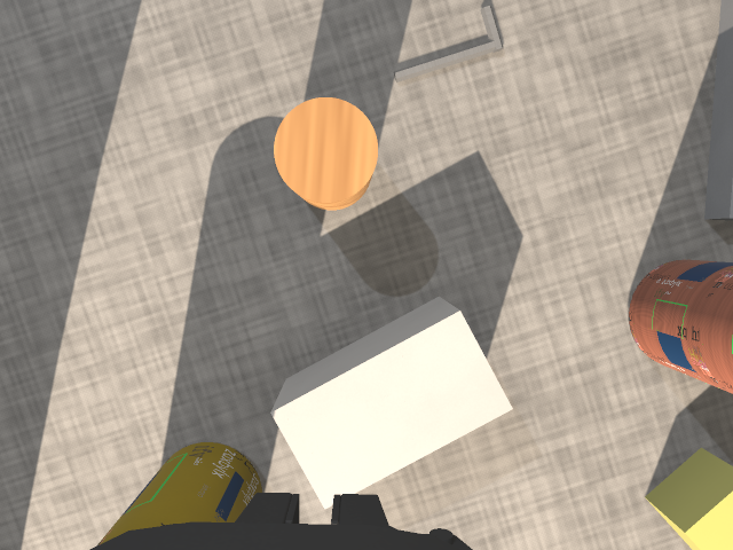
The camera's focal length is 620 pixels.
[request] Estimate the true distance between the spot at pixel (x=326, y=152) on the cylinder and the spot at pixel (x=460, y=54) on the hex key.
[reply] Around 4 inches
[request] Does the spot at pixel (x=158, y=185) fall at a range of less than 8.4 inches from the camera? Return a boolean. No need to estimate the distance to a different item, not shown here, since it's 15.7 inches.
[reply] False
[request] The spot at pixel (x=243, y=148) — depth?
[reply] Around 11.7 inches
